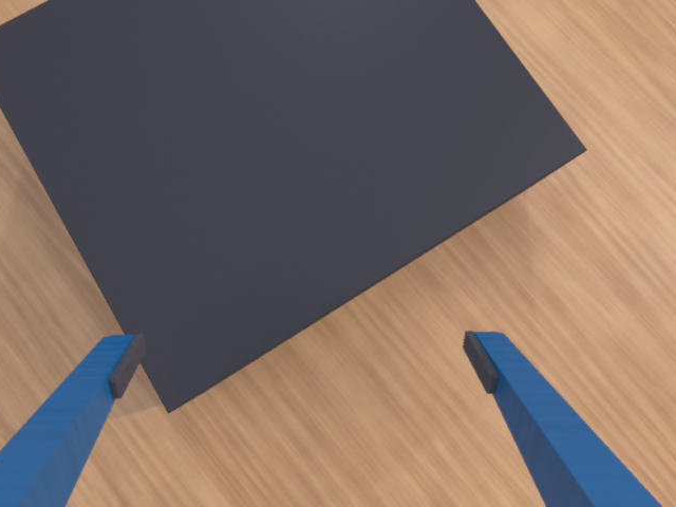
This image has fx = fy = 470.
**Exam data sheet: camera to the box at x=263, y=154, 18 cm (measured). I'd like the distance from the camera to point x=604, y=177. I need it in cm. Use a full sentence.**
The z-distance from the camera to point x=604, y=177 is 24 cm.

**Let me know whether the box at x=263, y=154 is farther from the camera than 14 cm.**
yes

